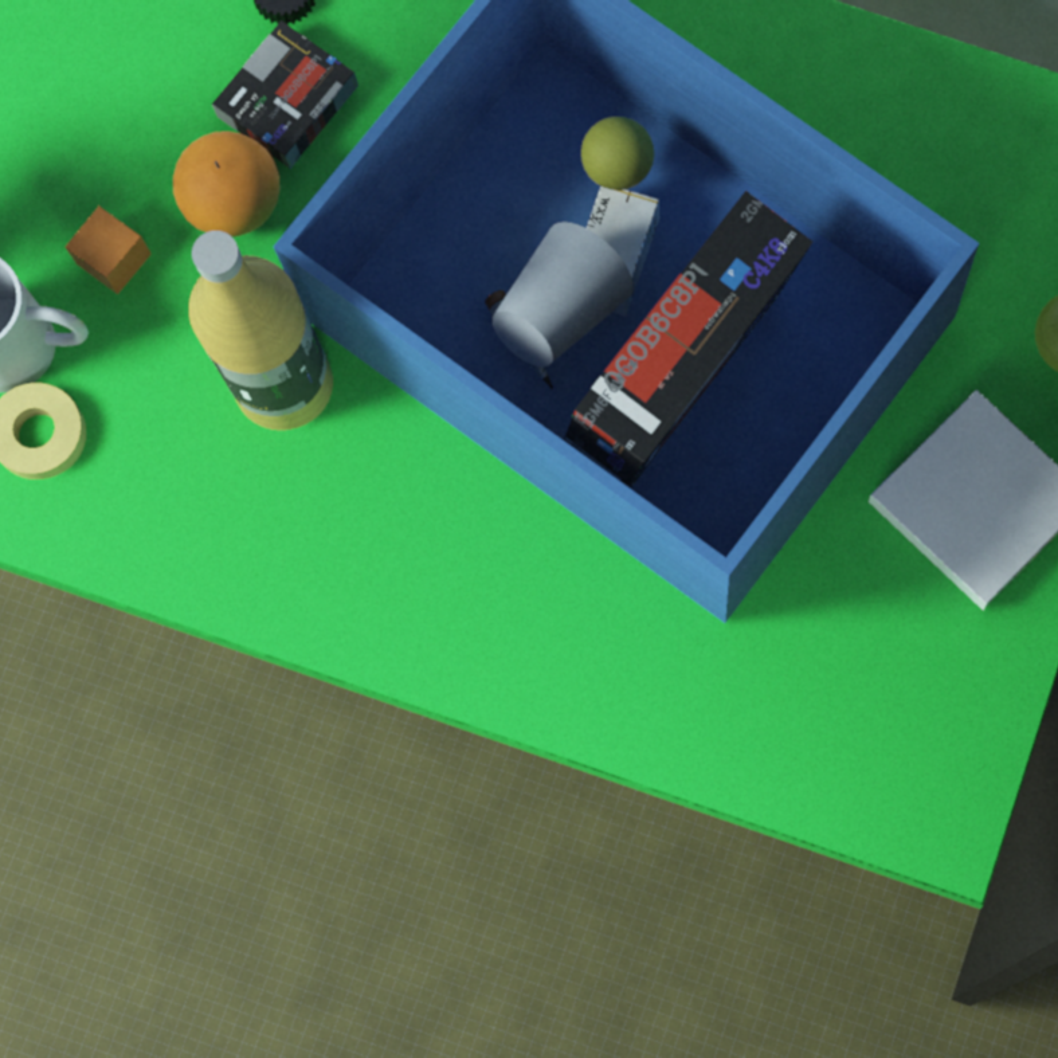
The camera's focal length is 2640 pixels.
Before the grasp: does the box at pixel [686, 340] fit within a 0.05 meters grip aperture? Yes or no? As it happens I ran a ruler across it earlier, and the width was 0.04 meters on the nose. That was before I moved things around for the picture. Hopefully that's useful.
Yes
